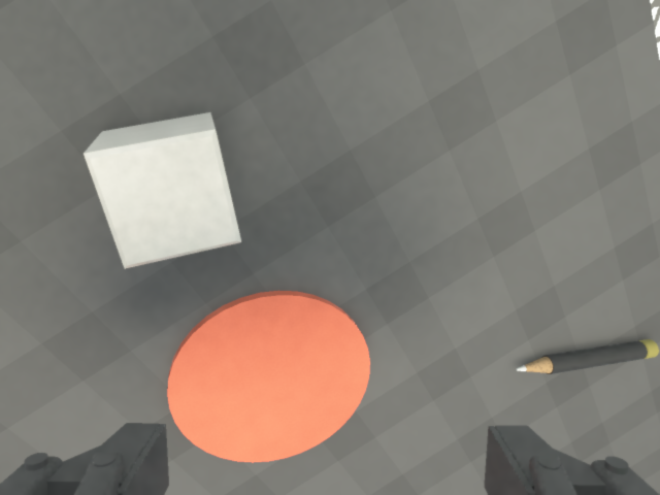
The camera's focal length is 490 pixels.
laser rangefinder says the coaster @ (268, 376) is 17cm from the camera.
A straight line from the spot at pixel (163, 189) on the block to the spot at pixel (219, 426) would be 9.8cm long.
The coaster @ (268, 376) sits 17cm from the camera.
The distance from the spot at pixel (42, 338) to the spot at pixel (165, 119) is 7.6cm.
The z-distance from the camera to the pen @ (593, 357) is 20.5cm.
